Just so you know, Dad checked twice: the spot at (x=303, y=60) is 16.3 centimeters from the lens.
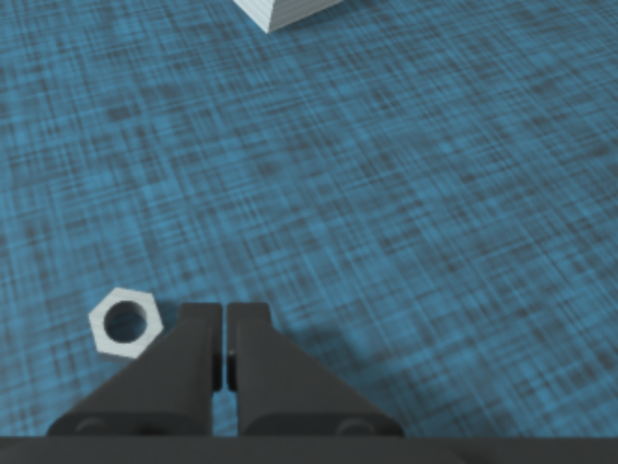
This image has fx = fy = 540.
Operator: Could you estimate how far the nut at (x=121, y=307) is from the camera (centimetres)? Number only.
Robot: 11.2
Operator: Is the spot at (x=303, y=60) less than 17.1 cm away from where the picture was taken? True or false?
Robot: True.
